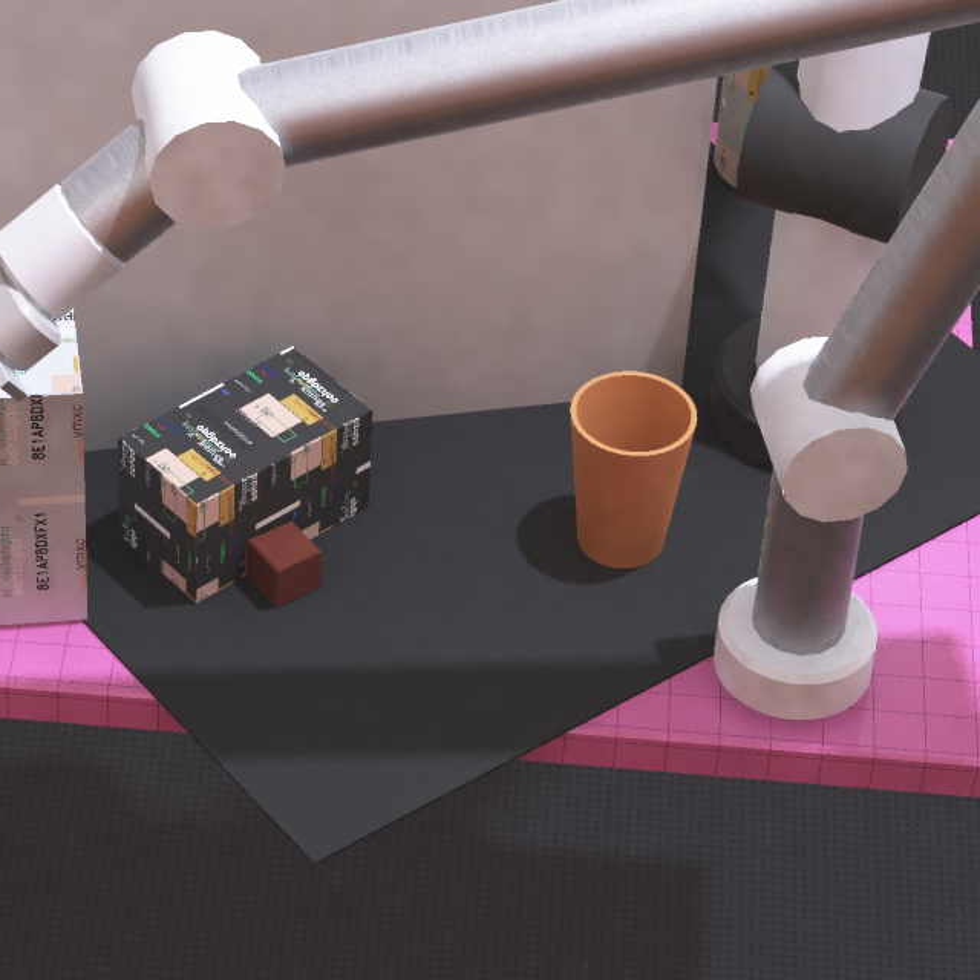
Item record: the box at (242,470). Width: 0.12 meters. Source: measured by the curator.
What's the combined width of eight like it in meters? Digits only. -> 0.96
